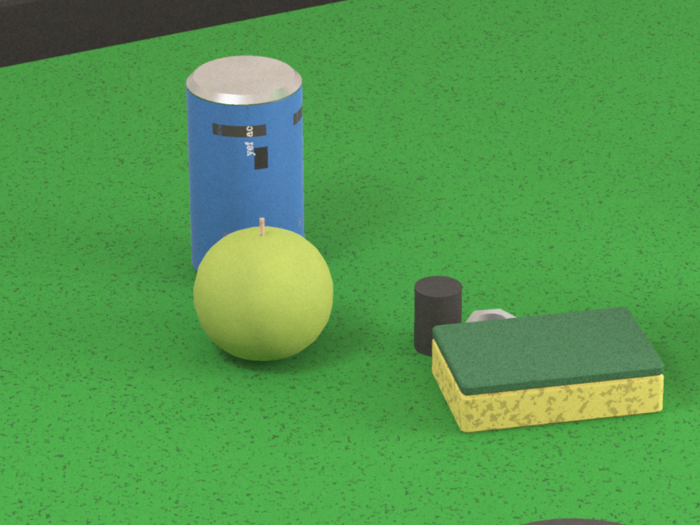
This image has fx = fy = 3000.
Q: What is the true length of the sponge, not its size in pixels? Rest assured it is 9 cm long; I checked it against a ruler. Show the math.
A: True size ≈ 9.0 cm (your figure)
There's nothing to calculate: the length is 9.0 cm.
